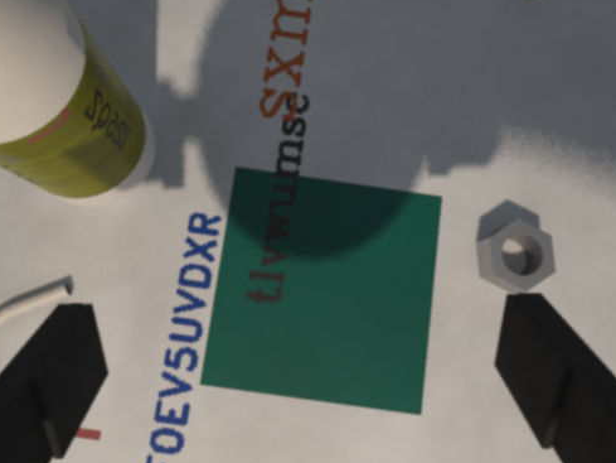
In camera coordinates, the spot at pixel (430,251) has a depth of 20.7cm.
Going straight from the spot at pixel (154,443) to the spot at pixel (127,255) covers 7.6cm.
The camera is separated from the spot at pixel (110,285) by 19.8cm.
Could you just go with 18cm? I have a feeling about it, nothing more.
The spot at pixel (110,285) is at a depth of 19.8cm.
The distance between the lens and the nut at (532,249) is 20.3cm.
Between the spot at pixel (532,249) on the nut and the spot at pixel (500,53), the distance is 9.1cm.
